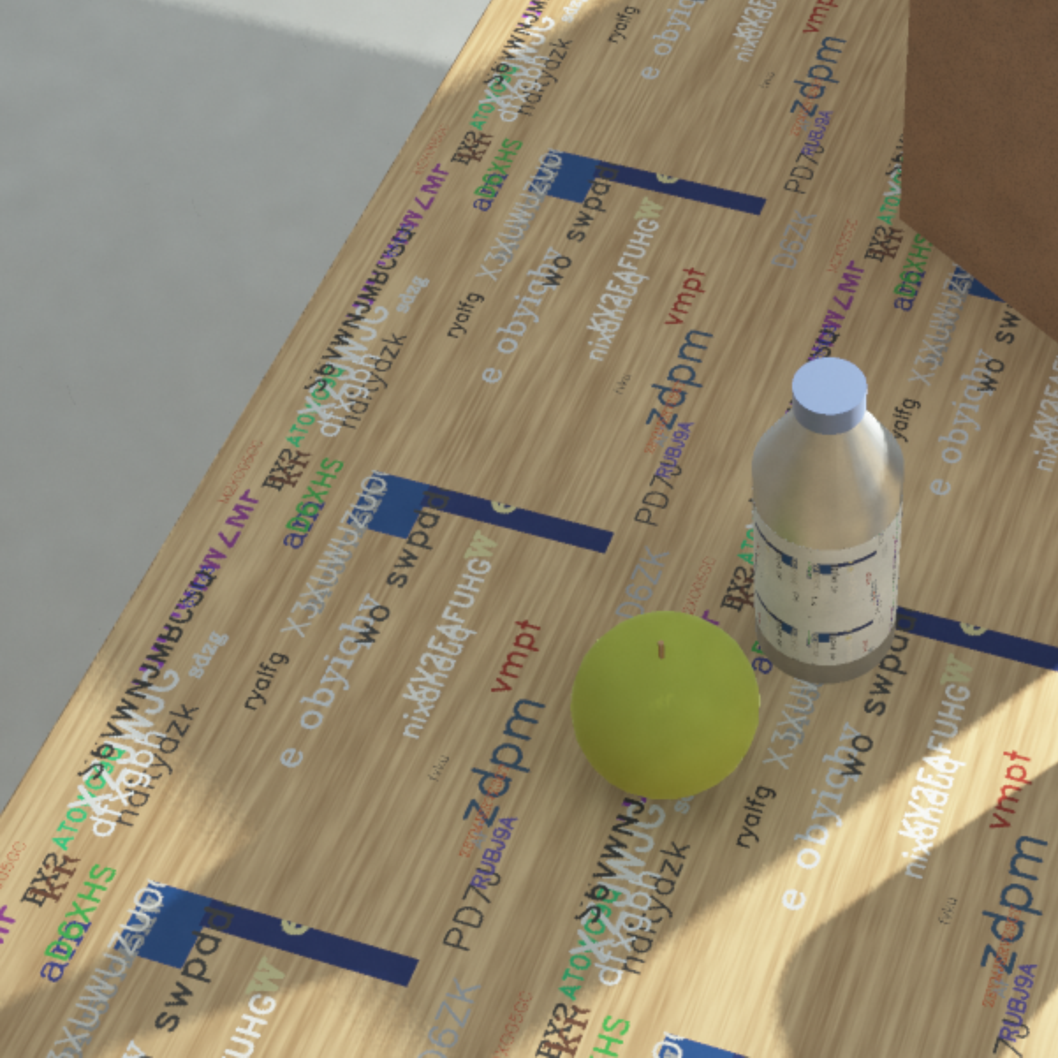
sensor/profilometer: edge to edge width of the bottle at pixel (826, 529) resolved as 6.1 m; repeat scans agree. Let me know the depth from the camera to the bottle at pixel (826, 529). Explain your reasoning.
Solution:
6.1 m can't be right, so I'll go by the picture.
Real span ≈ 6.1 cm
Opposite edges: (754, 521), (900, 521)
Apparent span = 900 − 754 = 146 px
Focal length ≈ 2430 px
Distance = focal length × real span ÷ apparent span = 2430 × 6.1 ÷ 146 = 101.5 cm
